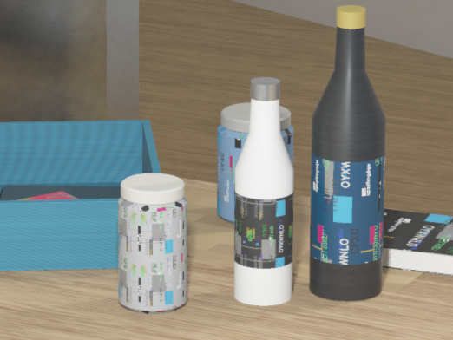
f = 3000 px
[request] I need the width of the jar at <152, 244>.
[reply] 0.07 m
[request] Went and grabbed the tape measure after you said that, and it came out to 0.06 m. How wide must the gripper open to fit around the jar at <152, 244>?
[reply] 0.06 m
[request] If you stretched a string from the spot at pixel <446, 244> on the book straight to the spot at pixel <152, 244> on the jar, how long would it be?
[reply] 0.31 m
